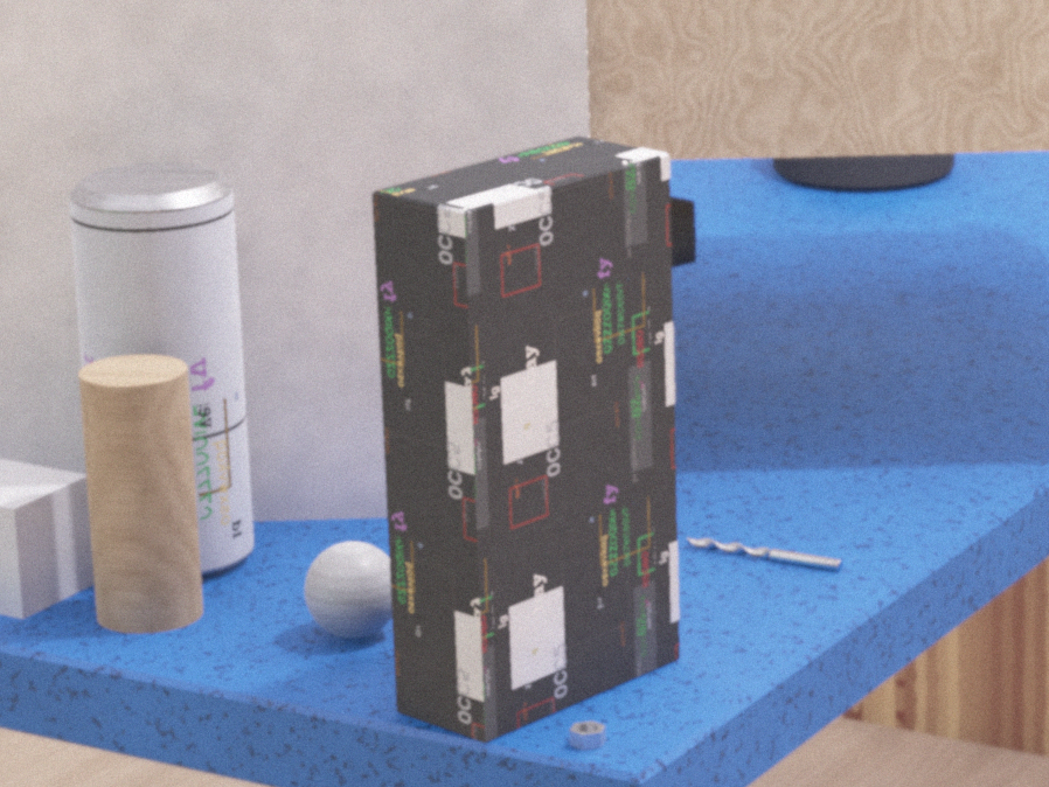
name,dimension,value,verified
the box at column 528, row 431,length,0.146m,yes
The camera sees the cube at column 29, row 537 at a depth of 1.022m.
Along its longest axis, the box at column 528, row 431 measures 0.146m.
